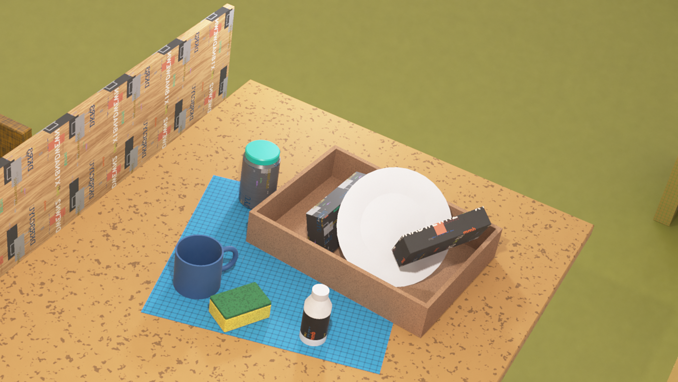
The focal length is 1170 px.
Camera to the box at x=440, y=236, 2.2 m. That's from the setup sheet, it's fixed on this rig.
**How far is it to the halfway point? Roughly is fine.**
1.1 m

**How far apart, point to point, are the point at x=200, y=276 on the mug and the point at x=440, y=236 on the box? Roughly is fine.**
0.5 m

